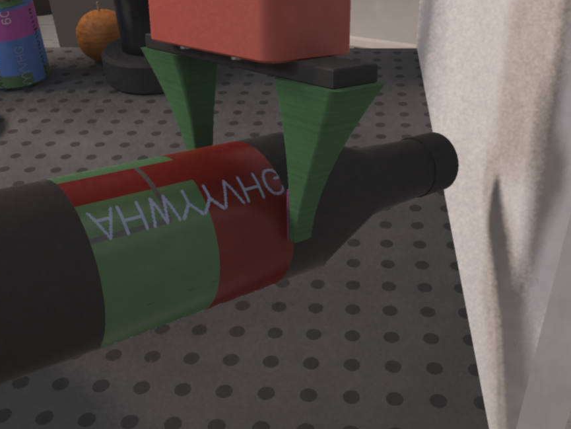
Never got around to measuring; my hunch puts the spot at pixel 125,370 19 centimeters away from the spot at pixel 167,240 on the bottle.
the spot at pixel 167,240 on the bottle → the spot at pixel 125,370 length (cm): 18.5
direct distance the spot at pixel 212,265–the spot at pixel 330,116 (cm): 6.5
